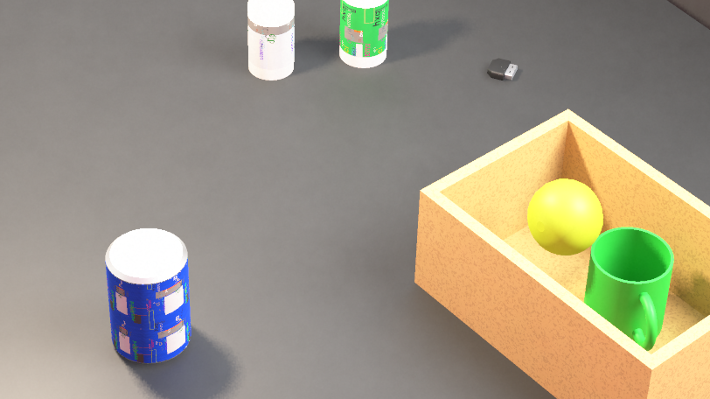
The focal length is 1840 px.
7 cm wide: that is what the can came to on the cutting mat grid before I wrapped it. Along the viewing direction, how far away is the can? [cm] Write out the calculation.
Physical size = 7.0 cm (given)
Edges: (108, 297), (189, 294)
Apparent size = sqrt((189 - 108)^2 + (297 - 294)^2) = 81 px
Distance = focal length * physical size / apparent size = 1840 * 7.0 / 81 = 159.0 cm
